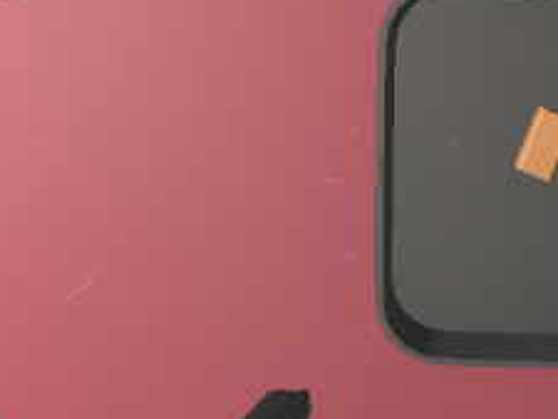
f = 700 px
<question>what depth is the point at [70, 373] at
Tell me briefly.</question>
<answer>Roughly 531 millimetres from the viewpoint.</answer>
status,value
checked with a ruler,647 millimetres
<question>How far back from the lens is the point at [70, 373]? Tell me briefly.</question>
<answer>The camera is 647 millimetres from the point at [70, 373].</answer>
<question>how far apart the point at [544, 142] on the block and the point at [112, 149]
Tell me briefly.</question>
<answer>Straight line: 347 millimetres.</answer>
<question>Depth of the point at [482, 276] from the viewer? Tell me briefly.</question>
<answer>The camera is 510 millimetres from the point at [482, 276].</answer>
